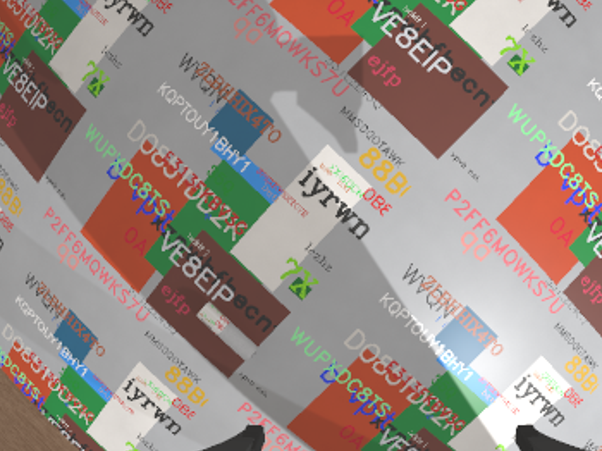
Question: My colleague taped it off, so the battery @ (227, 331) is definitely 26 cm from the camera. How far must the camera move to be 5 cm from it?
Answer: 21 cm

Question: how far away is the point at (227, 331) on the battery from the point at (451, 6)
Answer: 22 cm

